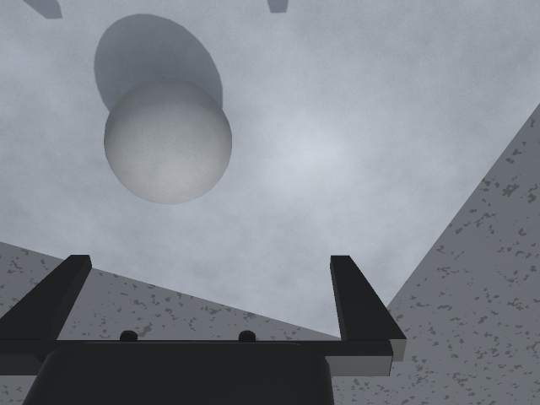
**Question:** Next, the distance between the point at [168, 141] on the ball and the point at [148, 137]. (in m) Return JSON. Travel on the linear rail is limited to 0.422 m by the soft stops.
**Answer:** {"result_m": 0.009}

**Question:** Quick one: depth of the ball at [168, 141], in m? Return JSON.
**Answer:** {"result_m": 0.218}

